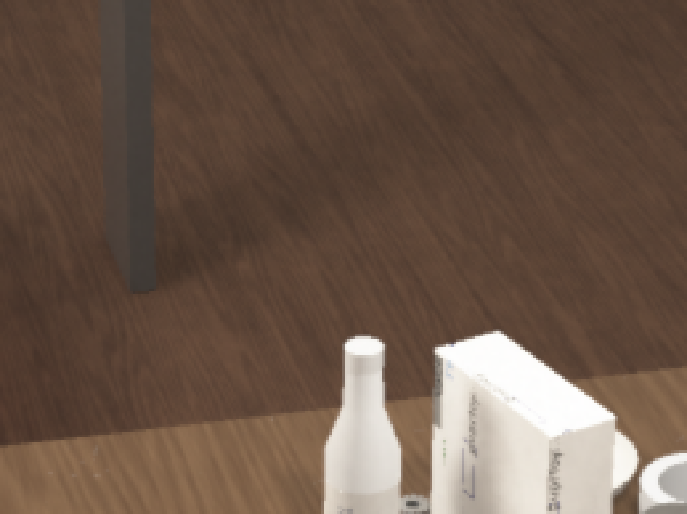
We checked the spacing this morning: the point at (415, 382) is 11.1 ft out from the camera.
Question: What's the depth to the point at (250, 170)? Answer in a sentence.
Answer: The camera sees the point at (250, 170) at a depth of 12.6 ft.

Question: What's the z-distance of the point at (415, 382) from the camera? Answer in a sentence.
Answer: Seen from the camera, the point at (415, 382) lies at a depth of 11.1 ft.

